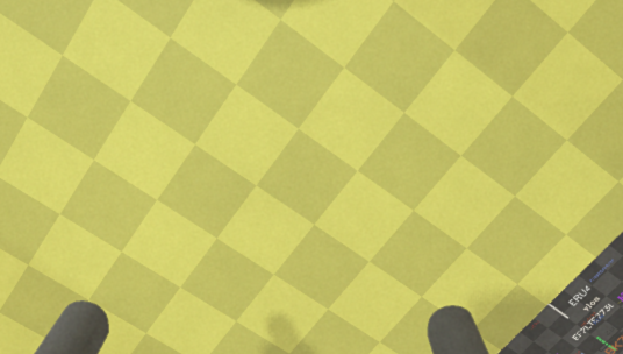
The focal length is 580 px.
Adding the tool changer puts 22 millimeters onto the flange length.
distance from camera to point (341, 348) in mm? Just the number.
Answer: 298
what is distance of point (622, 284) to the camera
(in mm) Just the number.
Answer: 1094
